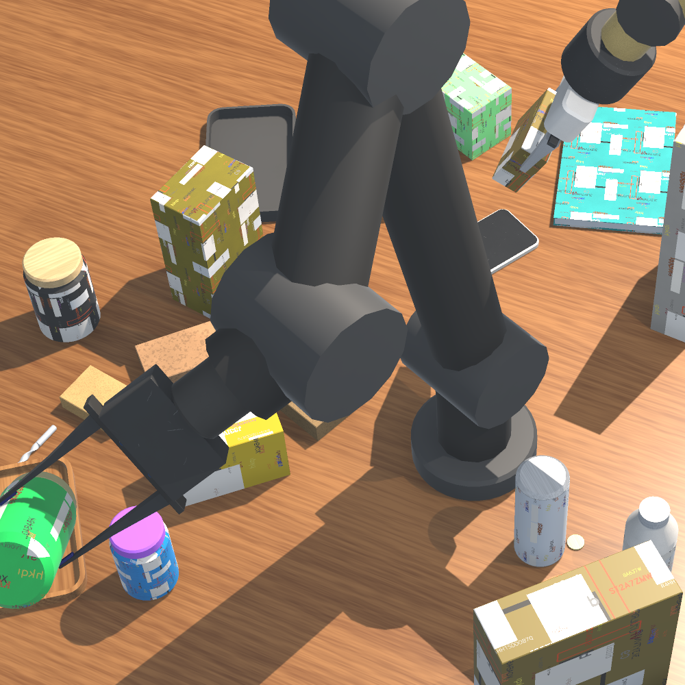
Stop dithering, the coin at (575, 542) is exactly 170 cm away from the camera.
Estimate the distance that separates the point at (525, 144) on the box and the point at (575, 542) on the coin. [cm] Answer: Approximately 41 cm
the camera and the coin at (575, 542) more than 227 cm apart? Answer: No
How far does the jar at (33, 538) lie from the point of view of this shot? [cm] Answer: Approximately 125 cm
